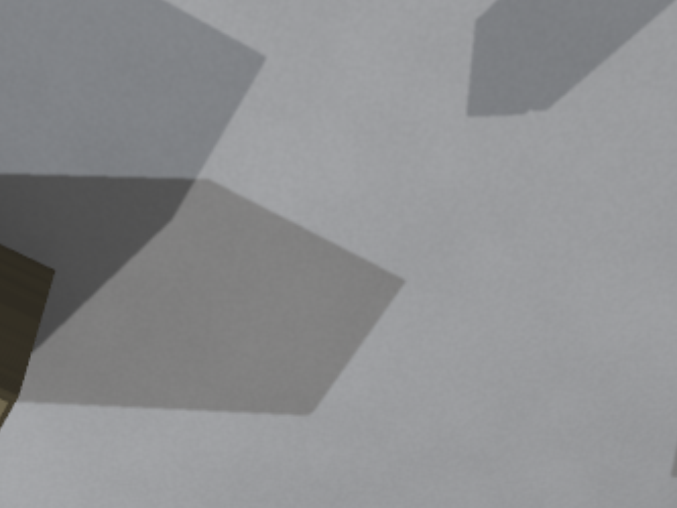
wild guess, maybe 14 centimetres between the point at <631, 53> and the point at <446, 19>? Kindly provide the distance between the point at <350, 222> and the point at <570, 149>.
about 3 centimetres
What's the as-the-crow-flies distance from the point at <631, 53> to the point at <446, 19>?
about 2.4 centimetres
